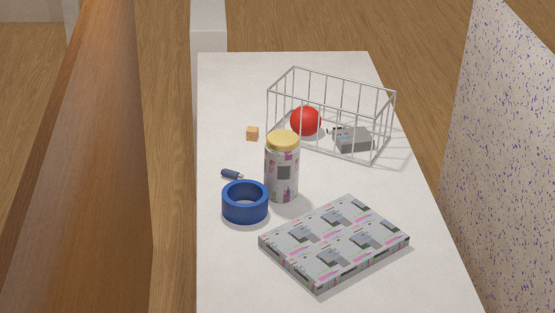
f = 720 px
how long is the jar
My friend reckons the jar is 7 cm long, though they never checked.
16 cm
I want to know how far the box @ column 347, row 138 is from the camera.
176 cm
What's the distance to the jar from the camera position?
151 cm
